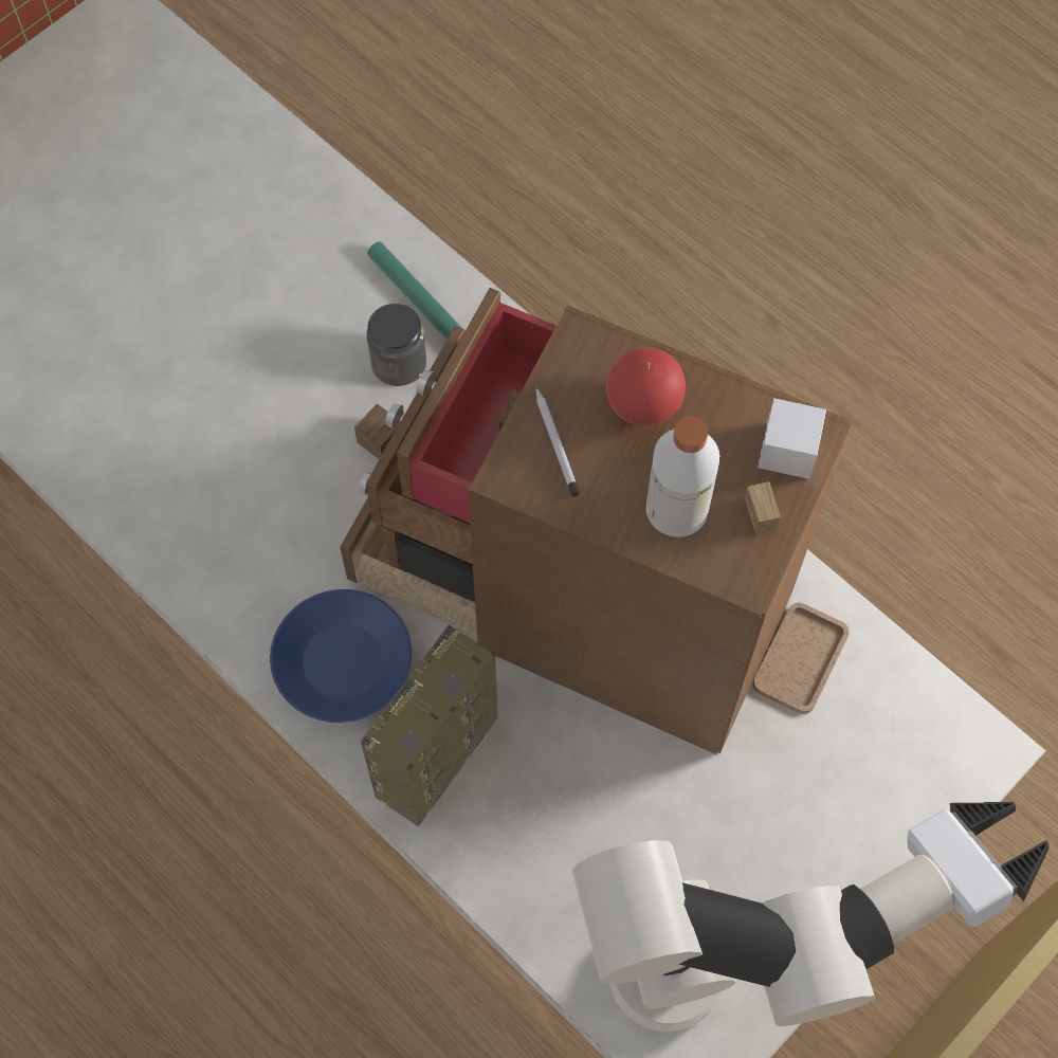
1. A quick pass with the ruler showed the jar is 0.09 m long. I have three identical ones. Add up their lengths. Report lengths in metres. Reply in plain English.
That would be 0.27 m.
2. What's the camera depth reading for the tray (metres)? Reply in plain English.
The camera depth at the tray is 1.82 m.
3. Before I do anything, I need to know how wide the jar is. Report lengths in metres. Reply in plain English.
The span of the jar from edge to edge is 0.06 m.
